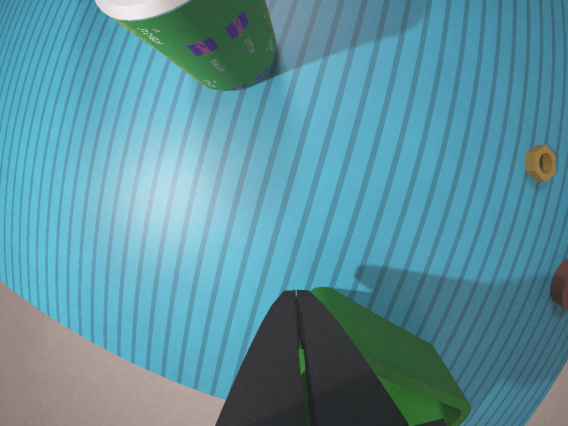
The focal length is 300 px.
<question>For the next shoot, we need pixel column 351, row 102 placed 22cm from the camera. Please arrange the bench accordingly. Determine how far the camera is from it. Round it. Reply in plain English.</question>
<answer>Pixel column 351, row 102 sits 19cm from the camera.</answer>
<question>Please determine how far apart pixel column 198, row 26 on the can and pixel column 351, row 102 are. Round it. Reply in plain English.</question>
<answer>Measured in 3D, the distance from pixel column 198, row 26 on the can to pixel column 351, row 102 is 12cm.</answer>
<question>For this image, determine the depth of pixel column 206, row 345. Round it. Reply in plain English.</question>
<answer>Relative to the camera, pixel column 206, row 345 sits at a depth of 23cm.</answer>
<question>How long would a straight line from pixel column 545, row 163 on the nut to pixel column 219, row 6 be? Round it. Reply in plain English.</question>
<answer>Measured point to point, pixel column 545, row 163 on the nut and pixel column 219, row 6 are 26cm apart.</answer>
